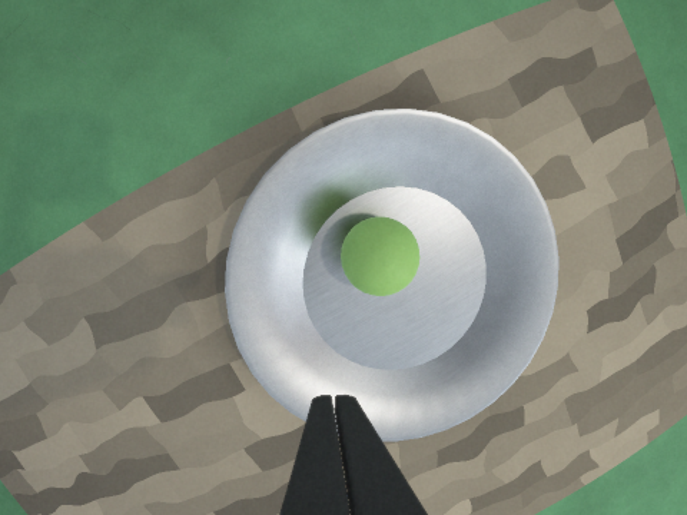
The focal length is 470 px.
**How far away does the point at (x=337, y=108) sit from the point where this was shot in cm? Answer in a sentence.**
The distance between the lens and the point at (x=337, y=108) is 24.2 cm.

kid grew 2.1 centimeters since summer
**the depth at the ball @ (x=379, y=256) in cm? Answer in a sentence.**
The ball @ (x=379, y=256) is at a depth of 21.5 cm.

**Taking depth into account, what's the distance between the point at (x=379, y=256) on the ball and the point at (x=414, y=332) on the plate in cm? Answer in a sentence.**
As the crow flies, the point at (x=379, y=256) on the ball to the point at (x=414, y=332) on the plate is 7.1 cm.

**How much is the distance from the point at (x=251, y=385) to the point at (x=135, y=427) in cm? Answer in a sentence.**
Taking depth into account, the point at (x=251, y=385) and the point at (x=135, y=427) are 8.5 cm apart.

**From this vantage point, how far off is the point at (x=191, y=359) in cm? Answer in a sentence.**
The distance between the lens and the point at (x=191, y=359) is 26.1 cm.

